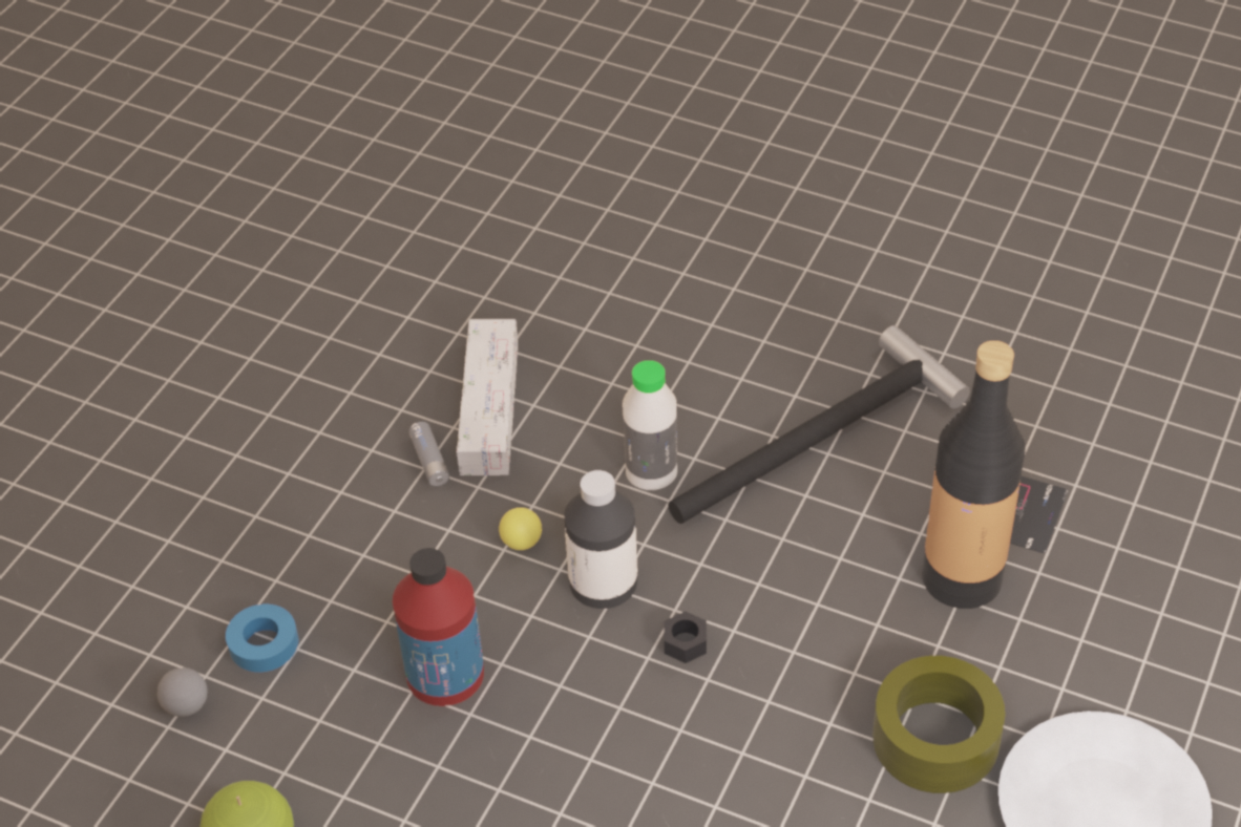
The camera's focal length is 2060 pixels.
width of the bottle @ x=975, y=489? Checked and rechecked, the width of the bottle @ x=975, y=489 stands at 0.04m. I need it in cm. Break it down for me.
Physical size = 4.0 cm (from the question)
There's nothing to calculate: the width is 4.0 cm.
